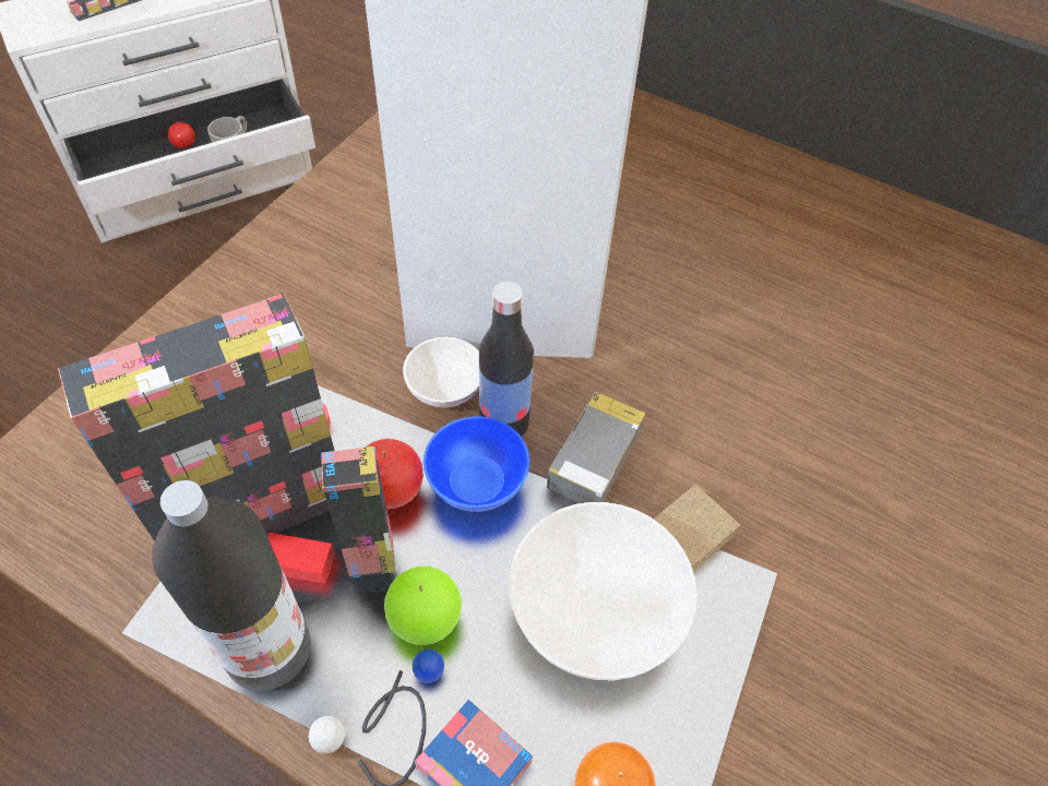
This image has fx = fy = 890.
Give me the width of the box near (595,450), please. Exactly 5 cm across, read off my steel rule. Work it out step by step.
Real span ≈ 5.0 cm, as given
So the width is 5.0 cm.
